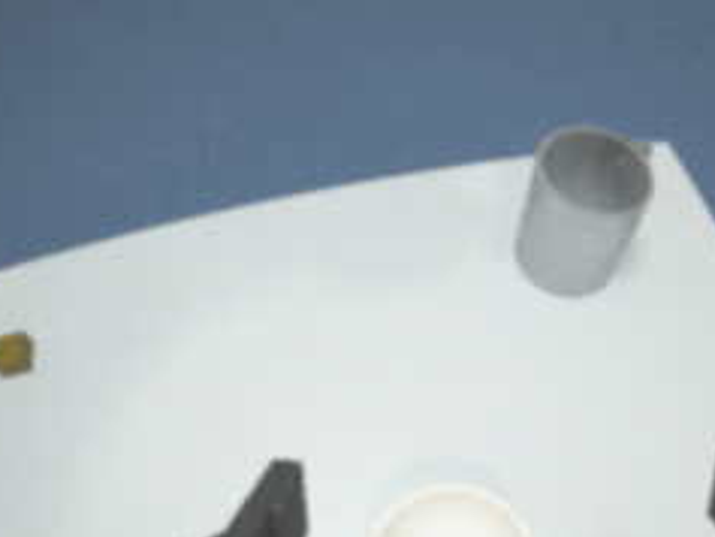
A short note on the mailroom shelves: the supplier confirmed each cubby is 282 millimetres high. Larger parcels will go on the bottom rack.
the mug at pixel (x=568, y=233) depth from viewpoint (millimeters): 291
